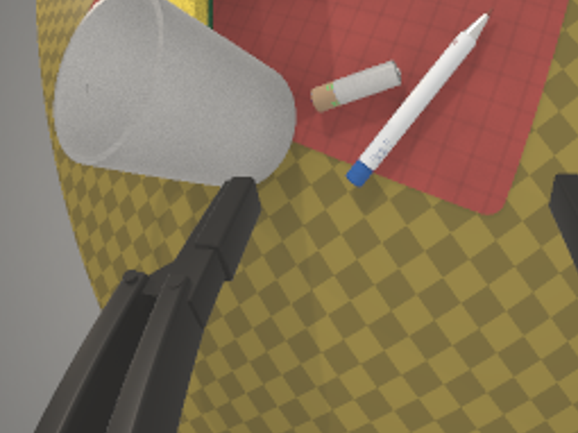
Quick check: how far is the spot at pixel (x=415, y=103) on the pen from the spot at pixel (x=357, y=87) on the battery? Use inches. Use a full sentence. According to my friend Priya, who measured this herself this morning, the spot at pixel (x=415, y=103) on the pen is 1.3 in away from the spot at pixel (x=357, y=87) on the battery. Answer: The straight-line distance between the spot at pixel (x=415, y=103) on the pen and the spot at pixel (x=357, y=87) on the battery is 1.3 in.
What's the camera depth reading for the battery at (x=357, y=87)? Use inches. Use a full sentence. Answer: The depth of the battery at (x=357, y=87) is 8.4 in.
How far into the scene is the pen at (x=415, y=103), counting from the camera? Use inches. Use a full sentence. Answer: The depth of the pen at (x=415, y=103) is 7.9 in.
